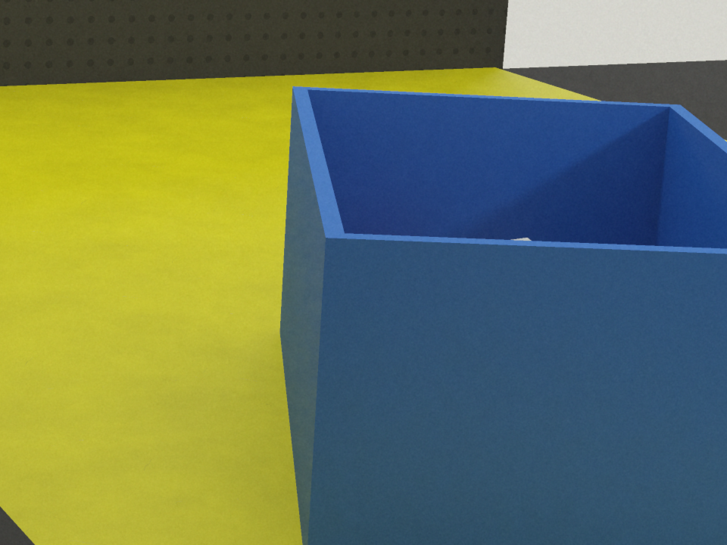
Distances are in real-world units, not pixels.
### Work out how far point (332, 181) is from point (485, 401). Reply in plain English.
As the crow flies, point (332, 181) to point (485, 401) is 37.5 cm.

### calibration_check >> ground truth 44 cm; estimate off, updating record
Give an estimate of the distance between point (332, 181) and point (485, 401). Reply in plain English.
The distance from point (332, 181) to point (485, 401) is 44 cm.

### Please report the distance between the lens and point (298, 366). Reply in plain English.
Measured from the camera, point (298, 366) is 119.1 cm away.

